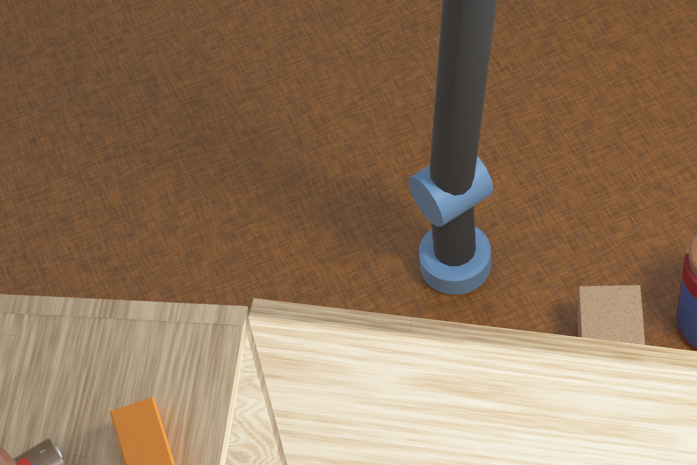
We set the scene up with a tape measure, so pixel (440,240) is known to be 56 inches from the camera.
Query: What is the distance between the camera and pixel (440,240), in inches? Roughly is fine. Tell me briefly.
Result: The distance between the lens and pixel (440,240) is 56 inches.
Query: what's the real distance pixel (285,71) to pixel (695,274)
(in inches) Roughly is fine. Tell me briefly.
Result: From pixel (285,71) to pixel (695,274) it is 19 inches.
